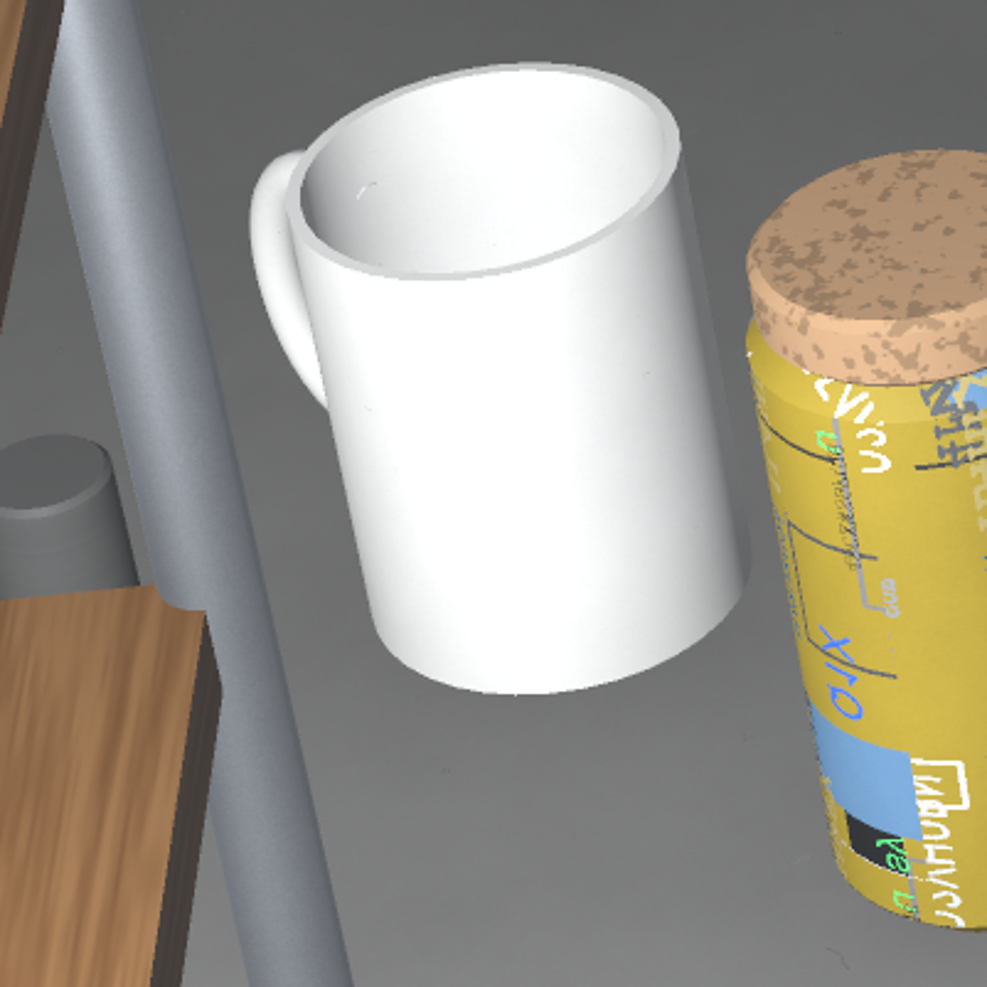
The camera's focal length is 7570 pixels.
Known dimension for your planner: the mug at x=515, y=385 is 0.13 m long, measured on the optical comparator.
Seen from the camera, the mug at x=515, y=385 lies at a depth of 1.52 m.
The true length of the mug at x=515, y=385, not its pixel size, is 0.13 m.
